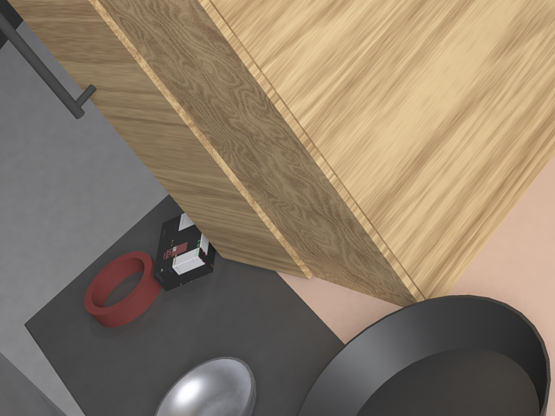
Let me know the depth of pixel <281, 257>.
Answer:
Approx. 127.6 cm
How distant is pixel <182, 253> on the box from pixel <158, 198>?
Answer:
Approx. 184.8 cm
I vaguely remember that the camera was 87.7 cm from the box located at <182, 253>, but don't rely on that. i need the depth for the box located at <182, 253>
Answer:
Approx. 139.5 cm
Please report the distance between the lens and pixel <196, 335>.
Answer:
Approx. 132.2 cm
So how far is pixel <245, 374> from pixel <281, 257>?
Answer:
Approx. 13.9 cm
